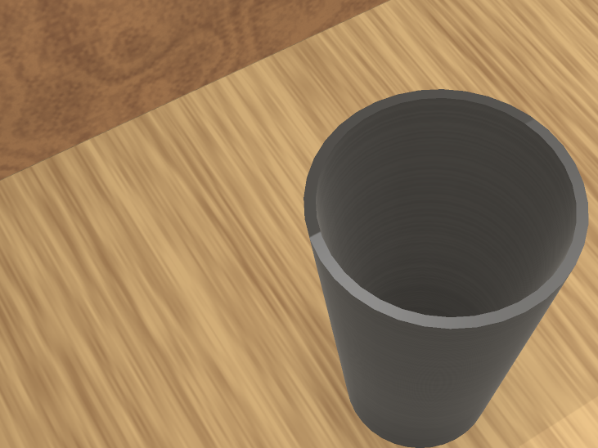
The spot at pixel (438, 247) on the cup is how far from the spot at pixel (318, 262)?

About 3.2 inches apart.

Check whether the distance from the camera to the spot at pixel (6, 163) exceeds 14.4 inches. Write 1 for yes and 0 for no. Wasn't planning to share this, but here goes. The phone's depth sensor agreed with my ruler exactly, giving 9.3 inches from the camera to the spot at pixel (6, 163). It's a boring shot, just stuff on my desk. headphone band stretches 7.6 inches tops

0

